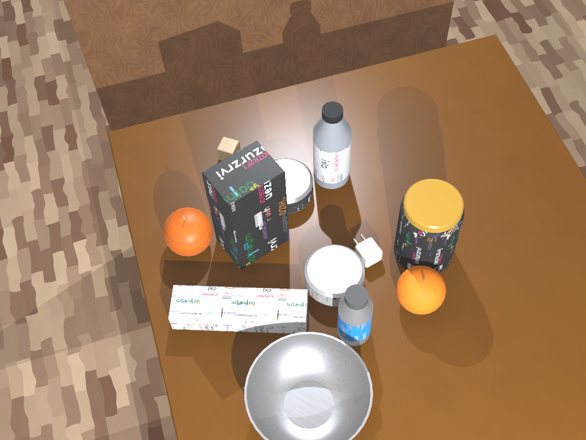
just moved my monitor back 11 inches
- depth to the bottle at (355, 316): 39 inches.
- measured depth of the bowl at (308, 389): 41 inches.
